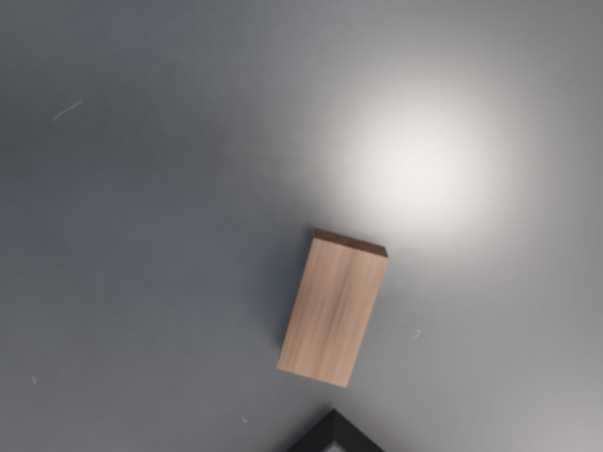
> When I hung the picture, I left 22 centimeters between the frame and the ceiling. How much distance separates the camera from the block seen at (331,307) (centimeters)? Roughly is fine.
19 centimeters
